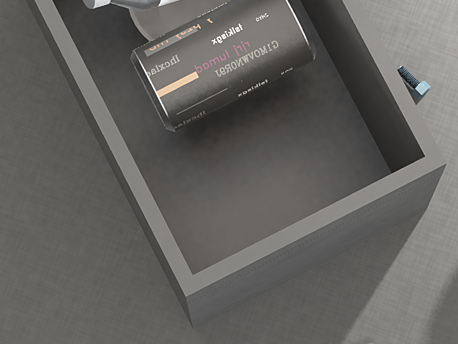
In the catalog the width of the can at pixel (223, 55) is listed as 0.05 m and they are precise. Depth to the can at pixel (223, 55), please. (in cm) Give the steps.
Real size = 5.0 cm (as stated)
Edges: (203, 13), (245, 94)
Size in the image = √((245 − 203)² + (94 − 13)²) = 91 px
Focal length ≈ 2660 px
Distance = focal length × real size ÷ size in the image = 2660 × 5.0 ÷ 91 = 146.2 cm
